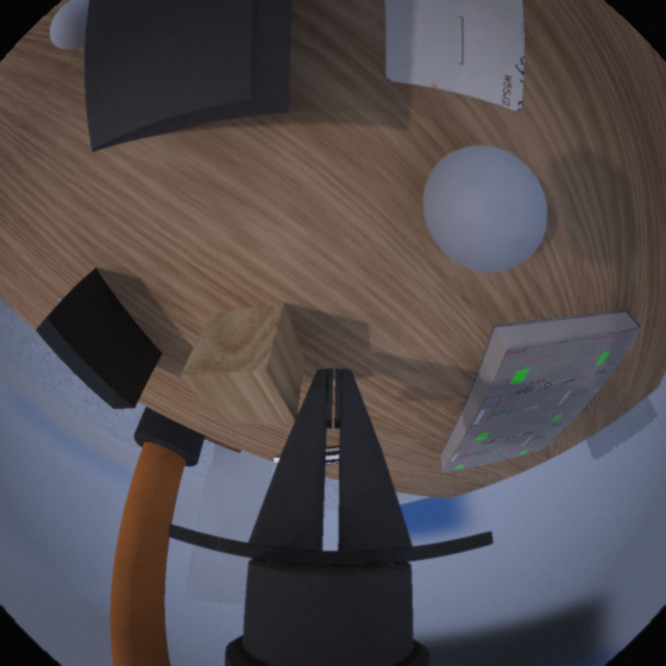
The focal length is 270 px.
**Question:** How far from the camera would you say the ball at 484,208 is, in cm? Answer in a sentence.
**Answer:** The camera is separated from the ball at 484,208 by 5.6 cm.

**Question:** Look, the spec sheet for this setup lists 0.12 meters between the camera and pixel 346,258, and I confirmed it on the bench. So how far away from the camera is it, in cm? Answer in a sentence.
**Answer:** In camera coordinates, pixel 346,258 has a depth of 12 cm.

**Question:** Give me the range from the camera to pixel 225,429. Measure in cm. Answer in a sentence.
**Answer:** The distance between the lens and pixel 225,429 is 25.3 cm.

